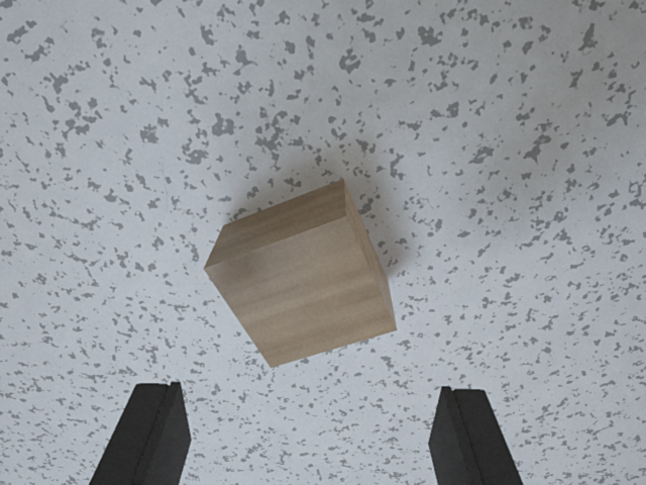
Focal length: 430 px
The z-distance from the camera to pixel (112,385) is 0.21 m.
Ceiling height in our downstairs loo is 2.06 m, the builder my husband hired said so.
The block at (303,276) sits 0.139 m from the camera.
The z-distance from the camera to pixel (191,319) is 0.188 m.
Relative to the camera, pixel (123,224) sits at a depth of 0.164 m.
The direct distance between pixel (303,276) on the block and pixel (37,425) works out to 0.188 m.
